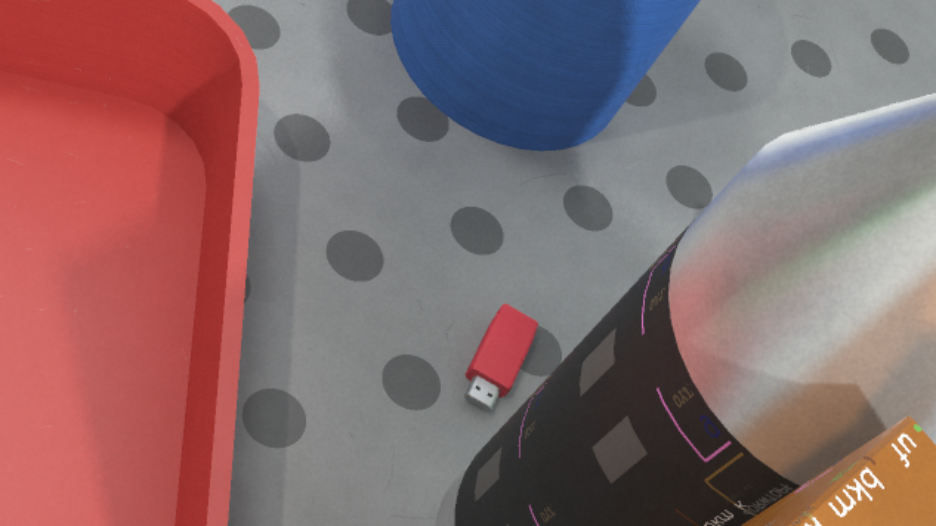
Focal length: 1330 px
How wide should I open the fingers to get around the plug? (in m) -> about 0.013 m
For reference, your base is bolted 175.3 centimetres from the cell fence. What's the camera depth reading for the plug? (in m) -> about 0.354 m
